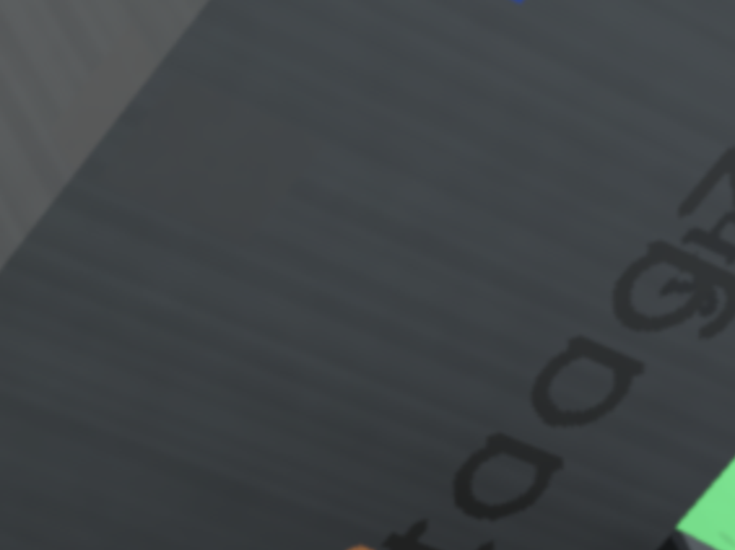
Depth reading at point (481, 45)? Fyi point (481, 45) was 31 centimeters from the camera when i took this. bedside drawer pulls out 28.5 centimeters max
31 centimeters.
